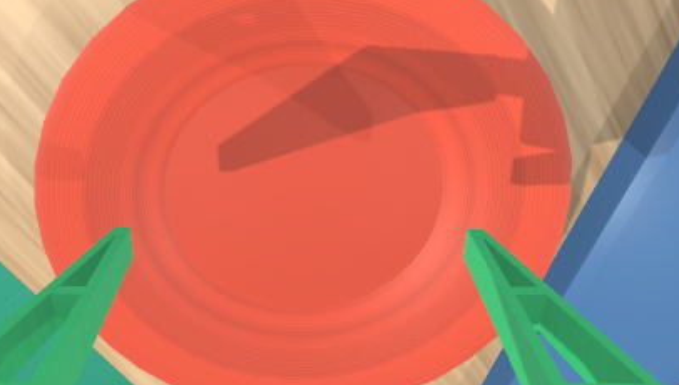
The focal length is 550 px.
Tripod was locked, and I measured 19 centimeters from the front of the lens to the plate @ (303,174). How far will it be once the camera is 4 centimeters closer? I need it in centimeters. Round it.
Going by the figure you gave, it's 15 centimeters.

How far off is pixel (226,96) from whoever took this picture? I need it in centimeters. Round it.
It's 17 centimeters away.

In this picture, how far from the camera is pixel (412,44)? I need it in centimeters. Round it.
The depth is 16 centimeters.

